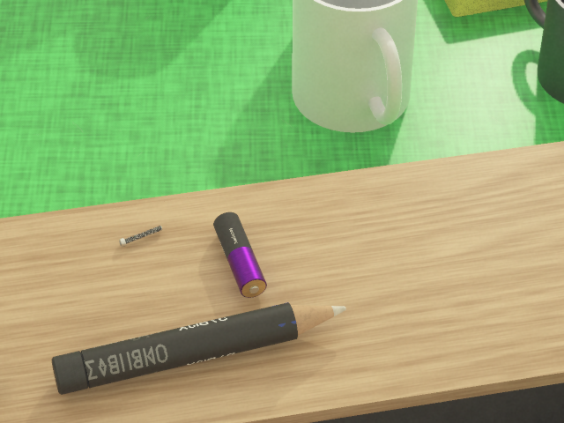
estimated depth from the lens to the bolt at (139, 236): 846 mm
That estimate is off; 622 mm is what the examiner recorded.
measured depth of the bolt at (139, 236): 622 mm
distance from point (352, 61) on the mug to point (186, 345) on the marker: 273 mm
